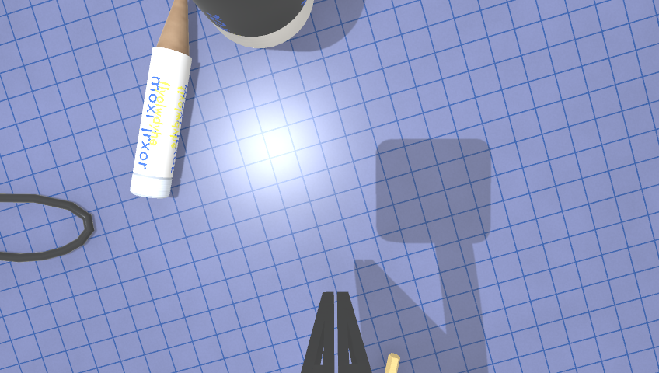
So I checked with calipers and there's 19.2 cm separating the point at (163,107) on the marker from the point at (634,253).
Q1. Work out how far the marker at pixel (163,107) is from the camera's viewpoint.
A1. Approx. 13.3 cm

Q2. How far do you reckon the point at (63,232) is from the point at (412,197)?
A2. Approx. 14.5 cm

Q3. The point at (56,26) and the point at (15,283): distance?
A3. Approx. 10.8 cm

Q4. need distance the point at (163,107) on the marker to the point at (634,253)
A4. 19.2 cm

